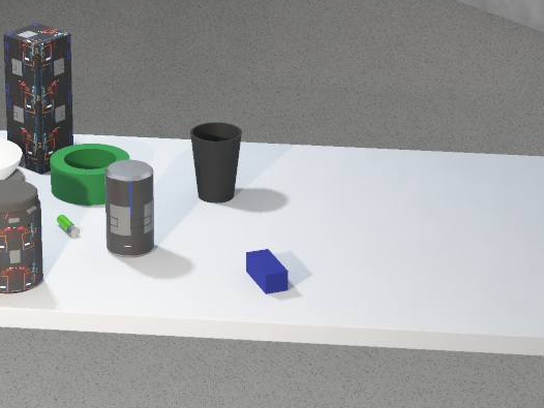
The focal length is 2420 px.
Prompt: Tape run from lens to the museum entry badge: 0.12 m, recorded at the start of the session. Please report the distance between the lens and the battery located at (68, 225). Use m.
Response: 3.39 m

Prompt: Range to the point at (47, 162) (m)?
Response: 3.59 m

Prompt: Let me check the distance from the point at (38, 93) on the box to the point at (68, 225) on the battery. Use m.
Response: 0.24 m

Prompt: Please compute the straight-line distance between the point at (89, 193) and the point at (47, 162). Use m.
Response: 0.14 m

